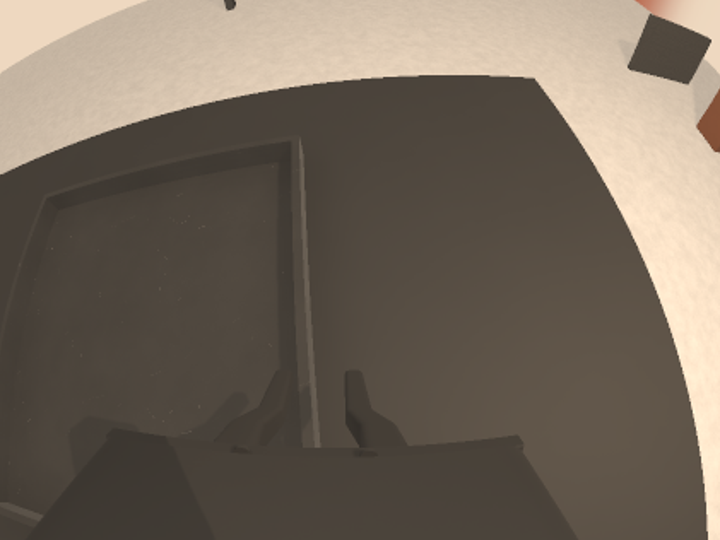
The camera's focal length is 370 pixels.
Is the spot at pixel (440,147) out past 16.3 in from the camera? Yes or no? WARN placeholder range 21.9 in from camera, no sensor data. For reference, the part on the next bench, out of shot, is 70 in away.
No
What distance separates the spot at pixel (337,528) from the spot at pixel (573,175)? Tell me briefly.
Looks like 12.9 in.
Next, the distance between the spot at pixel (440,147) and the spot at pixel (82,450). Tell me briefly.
Just about 14.2 in.
